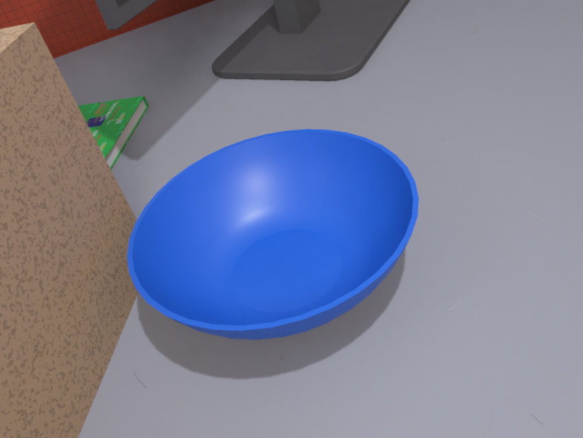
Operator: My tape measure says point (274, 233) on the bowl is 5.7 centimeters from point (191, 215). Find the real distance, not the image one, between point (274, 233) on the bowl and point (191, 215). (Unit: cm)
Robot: Straight-line distance, point (274, 233) on the bowl to point (191, 215): 5.7 centimeters.
